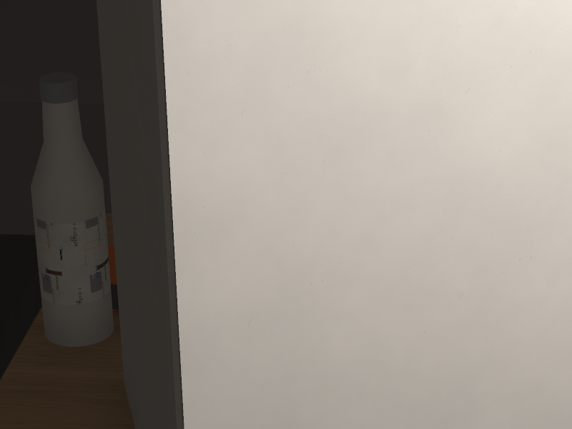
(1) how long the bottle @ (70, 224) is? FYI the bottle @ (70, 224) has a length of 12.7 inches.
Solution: 12.7 inches
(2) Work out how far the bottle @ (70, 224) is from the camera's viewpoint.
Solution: about 64.3 inches
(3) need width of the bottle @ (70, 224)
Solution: about 3.2 inches
